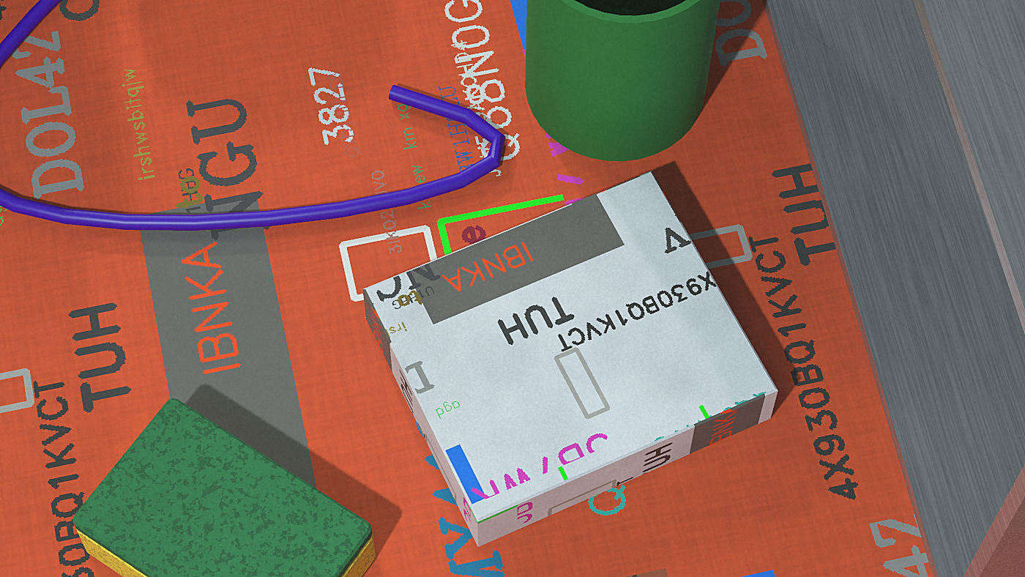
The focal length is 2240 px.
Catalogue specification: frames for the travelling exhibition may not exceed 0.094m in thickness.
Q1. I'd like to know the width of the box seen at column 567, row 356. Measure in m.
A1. 0.117 m.

